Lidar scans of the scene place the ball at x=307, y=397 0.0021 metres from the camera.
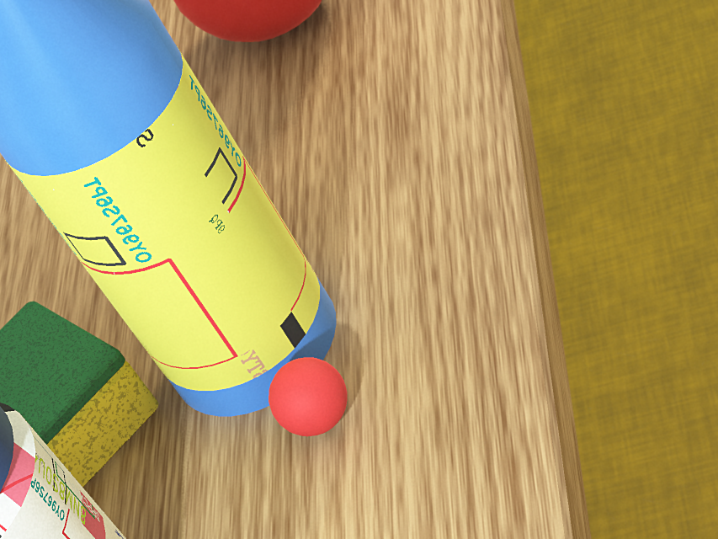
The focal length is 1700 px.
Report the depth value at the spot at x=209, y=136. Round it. 0.54 metres
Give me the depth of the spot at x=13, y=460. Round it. 0.48 metres
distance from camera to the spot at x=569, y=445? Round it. 0.55 metres
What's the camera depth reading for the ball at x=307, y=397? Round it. About 0.56 metres, going by the photo. Is 0.0021 metres a typo?
